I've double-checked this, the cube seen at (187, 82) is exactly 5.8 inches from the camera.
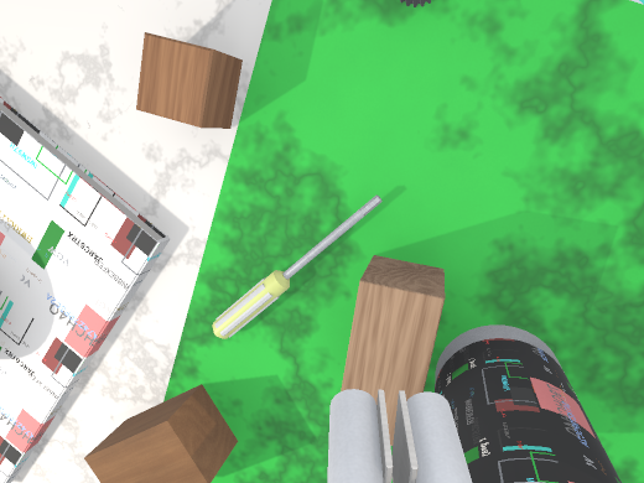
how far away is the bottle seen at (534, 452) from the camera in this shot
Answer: 3.8 inches.
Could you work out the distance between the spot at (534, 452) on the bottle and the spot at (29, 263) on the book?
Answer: 7.9 inches.
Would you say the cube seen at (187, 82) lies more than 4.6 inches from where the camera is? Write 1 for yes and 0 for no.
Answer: 1
